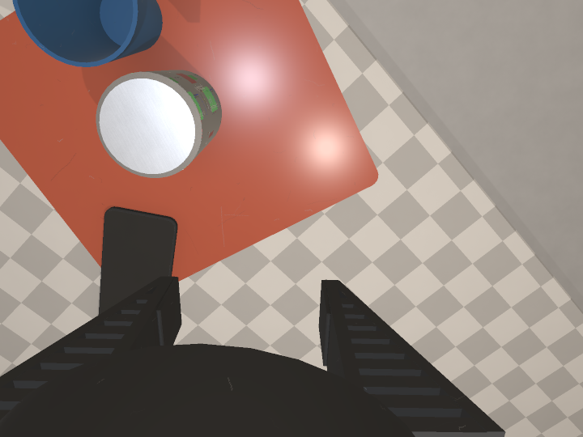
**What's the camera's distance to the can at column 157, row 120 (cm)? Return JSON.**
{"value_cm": 28.3}

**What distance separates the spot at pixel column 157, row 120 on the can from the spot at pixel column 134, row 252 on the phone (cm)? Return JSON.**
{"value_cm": 19.4}

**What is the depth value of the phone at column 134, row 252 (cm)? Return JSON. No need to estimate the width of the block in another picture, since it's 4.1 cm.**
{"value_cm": 42.9}

